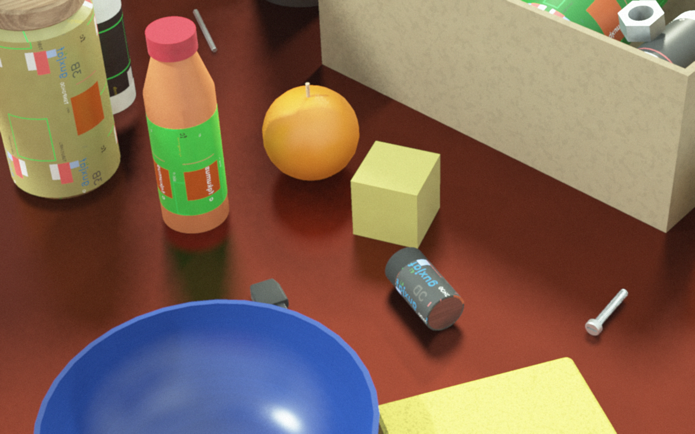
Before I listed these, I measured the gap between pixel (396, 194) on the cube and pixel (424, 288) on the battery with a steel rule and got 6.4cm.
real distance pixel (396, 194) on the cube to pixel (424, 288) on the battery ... 6.4cm
